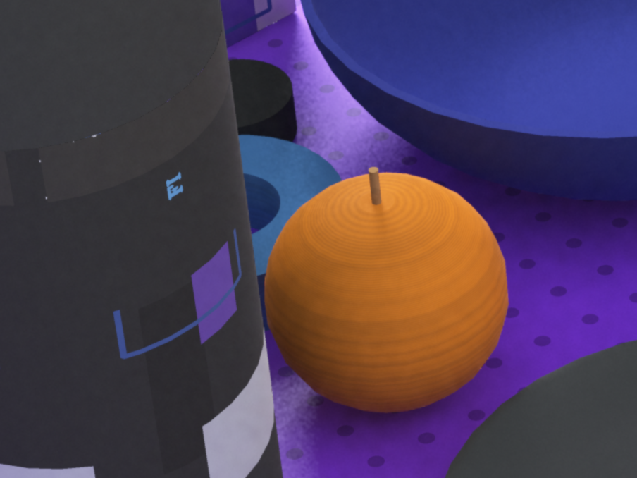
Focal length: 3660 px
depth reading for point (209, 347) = 84.8 cm
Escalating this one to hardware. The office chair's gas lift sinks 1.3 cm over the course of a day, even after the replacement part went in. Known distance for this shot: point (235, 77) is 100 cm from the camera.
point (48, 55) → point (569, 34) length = 30.9 cm
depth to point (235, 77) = 100 cm
